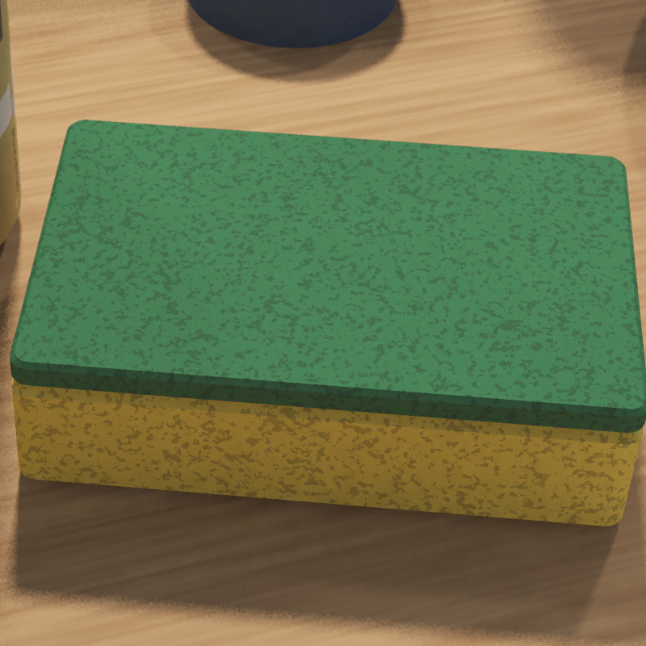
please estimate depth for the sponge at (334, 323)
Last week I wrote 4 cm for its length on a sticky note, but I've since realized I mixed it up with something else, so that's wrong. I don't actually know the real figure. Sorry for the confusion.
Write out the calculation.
Actual size ~ 11.4 cm
Edge pixels: (25, 293), (642, 344)
Size in the image = sqrt((642 - 25)**2 + (344 - 293)**2) = 619 px
Focal length ~ 1890 px
Distance from the camera = focal length * actual size / size in the image = 1890 * 11.4 / 619 = 34.8 cm
